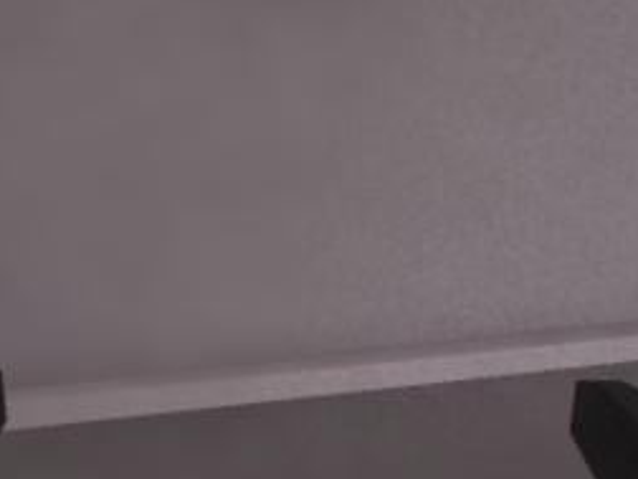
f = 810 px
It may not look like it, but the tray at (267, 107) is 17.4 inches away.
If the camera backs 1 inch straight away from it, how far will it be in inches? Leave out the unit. 18.4
